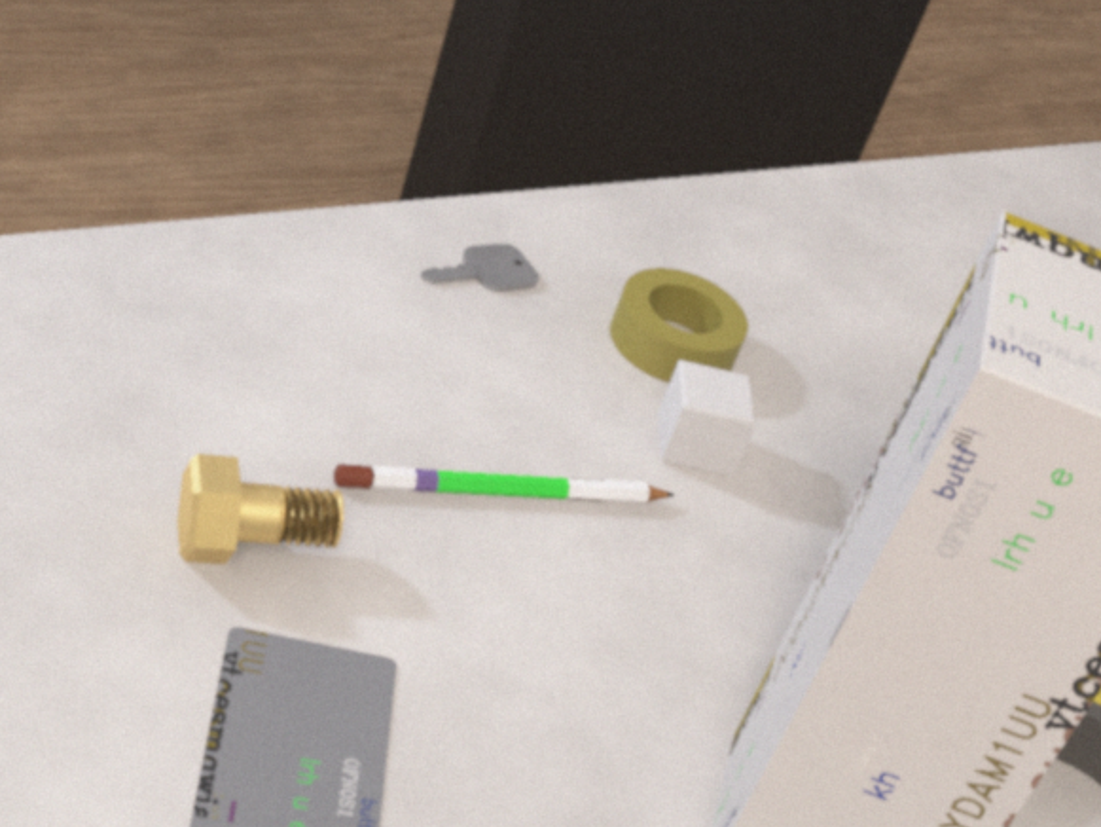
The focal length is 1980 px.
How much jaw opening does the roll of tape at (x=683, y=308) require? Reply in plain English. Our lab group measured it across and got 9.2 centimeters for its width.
9.2 centimeters

